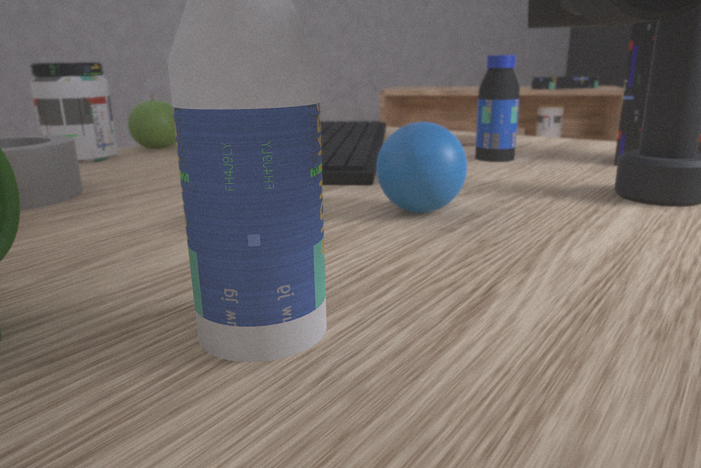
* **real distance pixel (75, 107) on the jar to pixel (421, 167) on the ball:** 44.8 cm.
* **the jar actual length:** 11.3 cm.
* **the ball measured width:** 6.4 cm.
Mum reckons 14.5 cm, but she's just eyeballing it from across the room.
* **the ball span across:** 6.4 cm.
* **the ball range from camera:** 36.8 cm.
